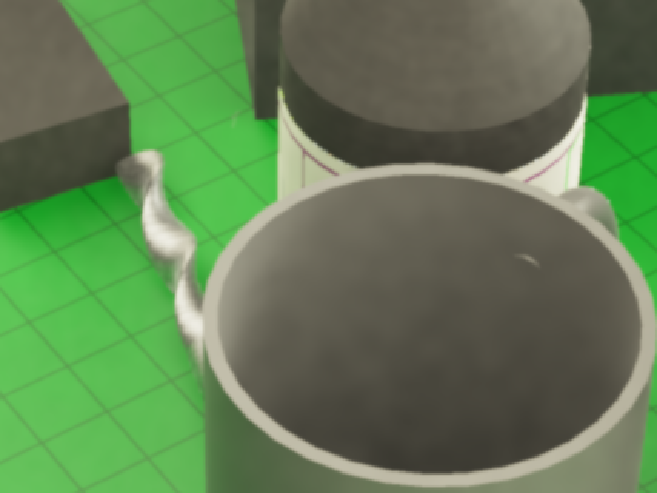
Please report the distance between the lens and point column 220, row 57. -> The depth is 31.3 inches.
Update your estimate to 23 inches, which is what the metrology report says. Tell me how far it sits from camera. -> 23 inches, going by the figure you gave.
